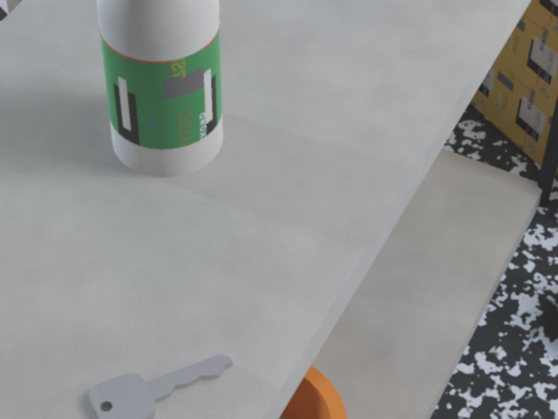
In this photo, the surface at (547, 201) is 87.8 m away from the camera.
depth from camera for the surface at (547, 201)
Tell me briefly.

I think there's been a mix-up: it looks like 87.8cm, not 87.8 m.

